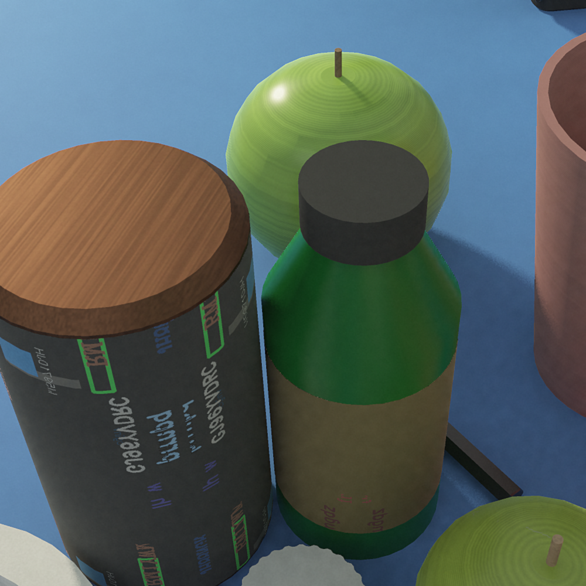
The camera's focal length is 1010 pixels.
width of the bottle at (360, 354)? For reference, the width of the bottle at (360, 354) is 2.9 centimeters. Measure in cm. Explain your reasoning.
True size ≈ 2.9 cm (given)
So the width is 2.9 cm.
